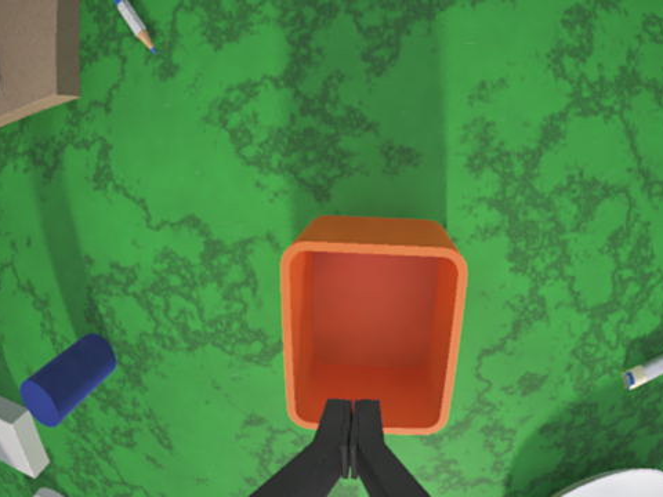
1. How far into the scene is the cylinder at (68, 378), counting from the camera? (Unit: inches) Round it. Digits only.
9
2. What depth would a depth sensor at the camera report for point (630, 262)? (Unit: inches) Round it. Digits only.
9
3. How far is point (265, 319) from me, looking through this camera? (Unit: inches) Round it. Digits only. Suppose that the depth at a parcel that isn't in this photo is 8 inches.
11
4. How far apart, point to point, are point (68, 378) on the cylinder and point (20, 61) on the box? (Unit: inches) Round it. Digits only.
9
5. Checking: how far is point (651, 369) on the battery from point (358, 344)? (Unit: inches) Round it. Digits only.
9
